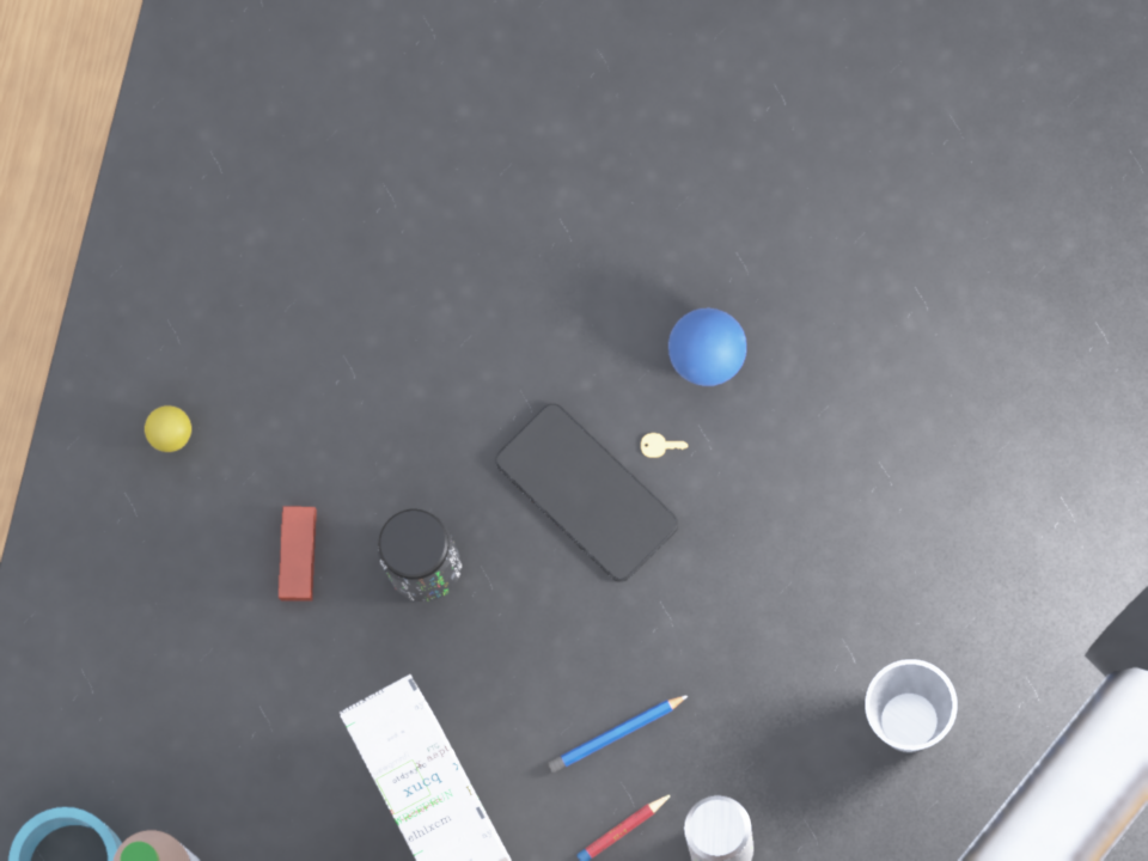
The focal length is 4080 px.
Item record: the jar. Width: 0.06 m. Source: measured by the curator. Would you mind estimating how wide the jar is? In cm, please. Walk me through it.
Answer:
True size = 6.0 cm (as stated)
There's nothing to calculate: the width is 6.0 cm.
